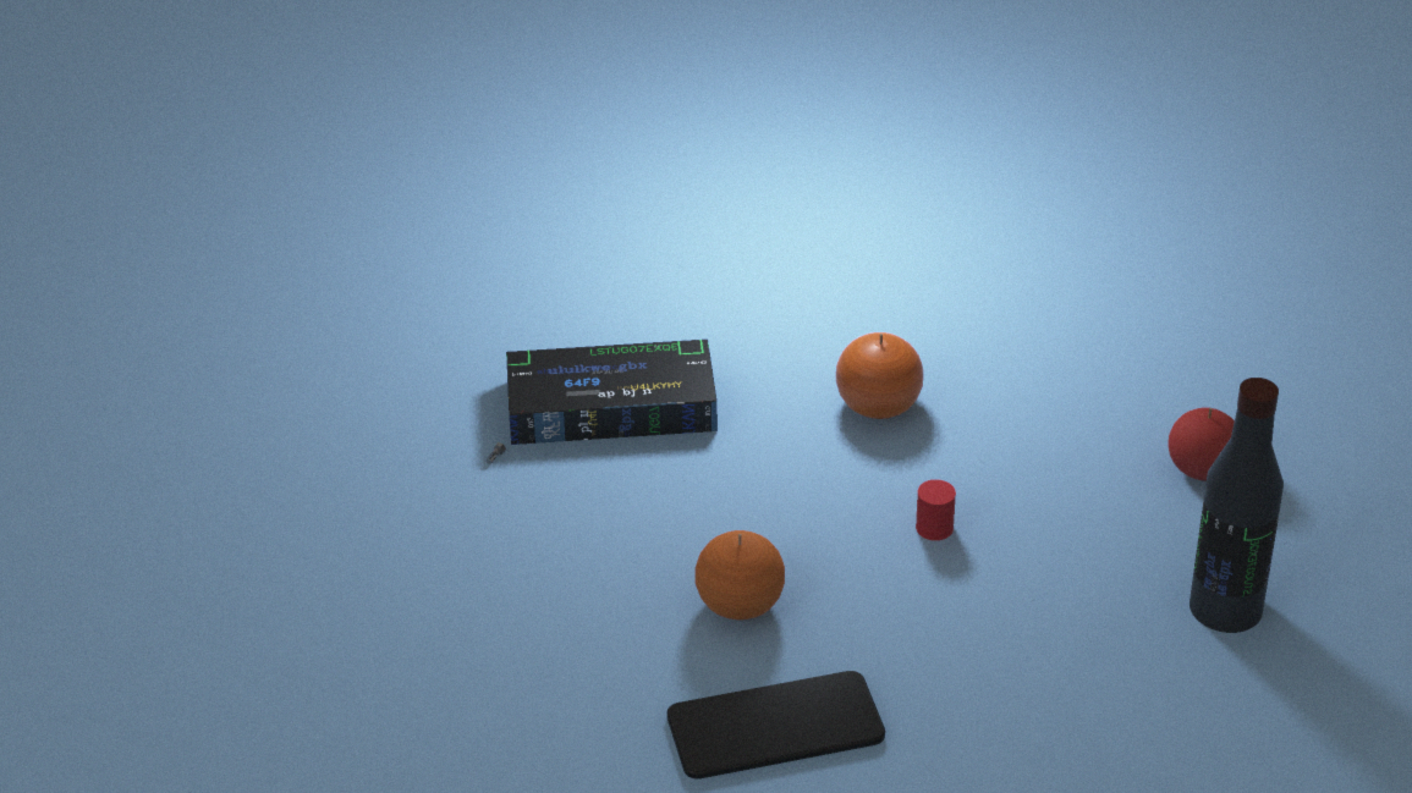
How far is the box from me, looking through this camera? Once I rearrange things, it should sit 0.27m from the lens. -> 2.29m.
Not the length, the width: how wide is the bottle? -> 0.06m.
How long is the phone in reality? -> 0.16m.
